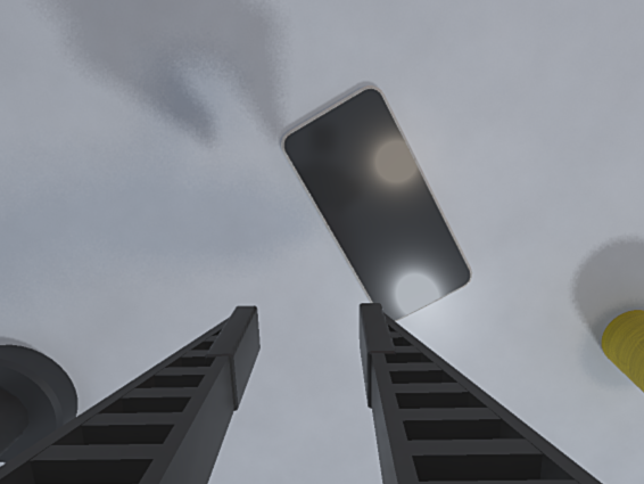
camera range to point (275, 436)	303 mm
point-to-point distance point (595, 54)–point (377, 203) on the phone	165 mm
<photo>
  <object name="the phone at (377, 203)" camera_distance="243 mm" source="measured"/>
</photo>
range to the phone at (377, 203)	243 mm
